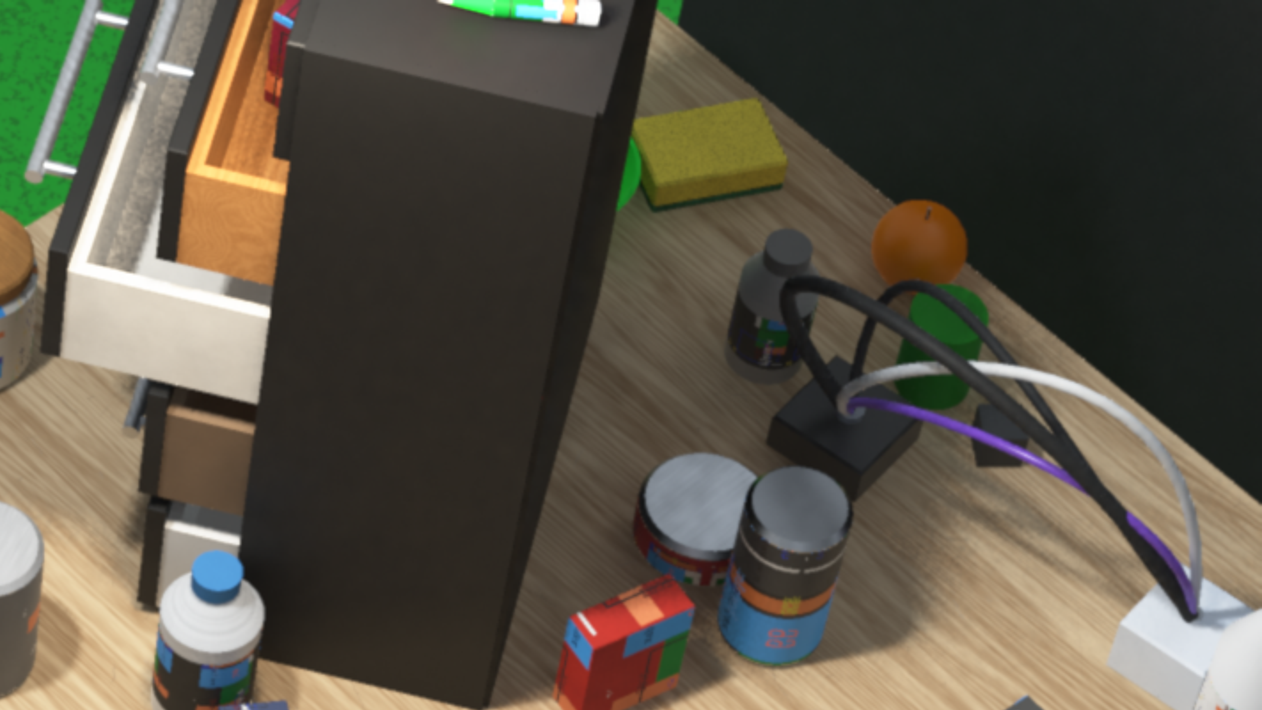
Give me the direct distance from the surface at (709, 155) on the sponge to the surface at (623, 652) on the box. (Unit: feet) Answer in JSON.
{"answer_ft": 1.5}
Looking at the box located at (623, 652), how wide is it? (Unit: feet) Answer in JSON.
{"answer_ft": 0.3}
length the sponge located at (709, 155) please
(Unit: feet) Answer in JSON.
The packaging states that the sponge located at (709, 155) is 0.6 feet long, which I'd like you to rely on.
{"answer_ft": 0.6}
